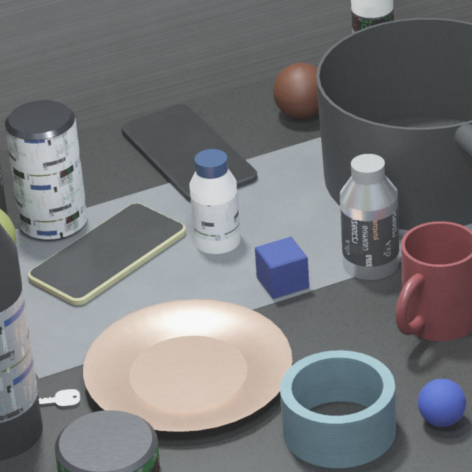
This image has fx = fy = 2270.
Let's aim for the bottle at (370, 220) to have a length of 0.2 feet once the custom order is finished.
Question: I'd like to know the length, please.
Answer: 0.4 feet

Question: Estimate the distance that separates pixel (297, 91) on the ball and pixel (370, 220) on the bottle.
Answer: 0.9 feet

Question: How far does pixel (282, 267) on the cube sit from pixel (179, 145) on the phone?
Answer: 0.9 feet

